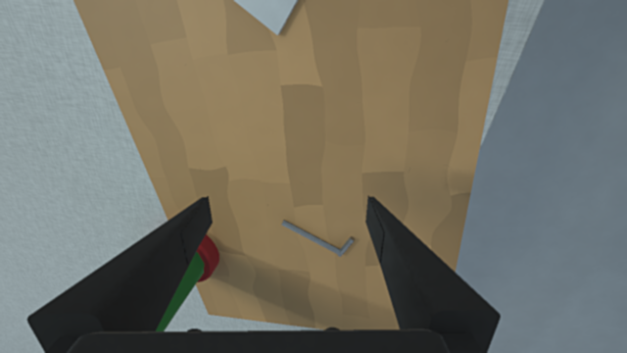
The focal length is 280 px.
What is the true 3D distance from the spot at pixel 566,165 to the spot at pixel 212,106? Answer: 1.015 m.
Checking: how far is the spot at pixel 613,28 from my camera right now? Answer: 0.655 m.
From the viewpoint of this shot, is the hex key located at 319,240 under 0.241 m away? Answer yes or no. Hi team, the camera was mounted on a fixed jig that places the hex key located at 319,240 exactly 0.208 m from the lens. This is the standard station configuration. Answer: Yes.
